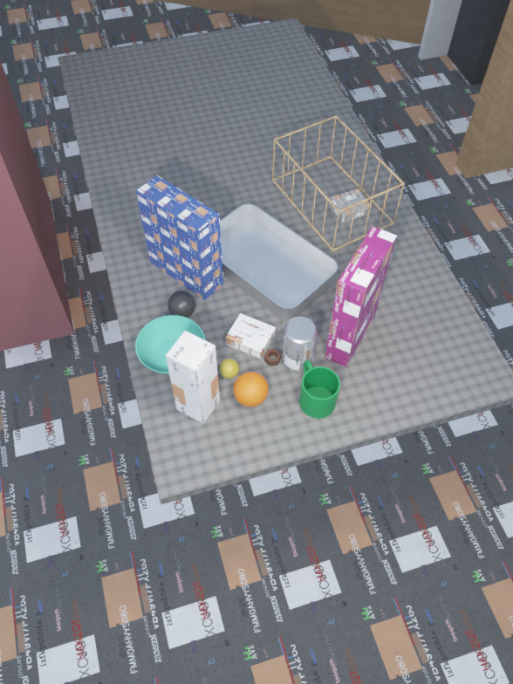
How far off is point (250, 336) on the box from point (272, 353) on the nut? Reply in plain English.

Straight-line distance, point (272, 353) on the nut to point (250, 336) on the box: 0.06m.

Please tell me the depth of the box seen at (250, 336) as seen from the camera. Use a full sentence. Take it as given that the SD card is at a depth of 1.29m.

The distance from the camera to the box seen at (250, 336) is 1.39m.

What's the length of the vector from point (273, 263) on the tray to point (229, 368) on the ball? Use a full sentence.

As the crow flies, point (273, 263) on the tray to point (229, 368) on the ball is 0.34m.

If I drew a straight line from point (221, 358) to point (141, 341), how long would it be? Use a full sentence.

In the real scene, point (221, 358) and point (141, 341) are separated by 0.17m, point to point.

